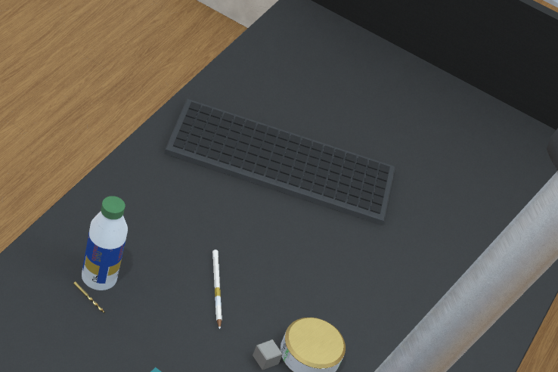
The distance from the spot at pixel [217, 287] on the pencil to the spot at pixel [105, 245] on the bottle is 19 centimetres.
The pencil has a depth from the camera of 156 centimetres.
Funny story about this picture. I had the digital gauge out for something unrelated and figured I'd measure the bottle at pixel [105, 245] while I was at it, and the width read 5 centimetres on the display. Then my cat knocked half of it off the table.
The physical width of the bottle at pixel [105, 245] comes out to 5 centimetres.
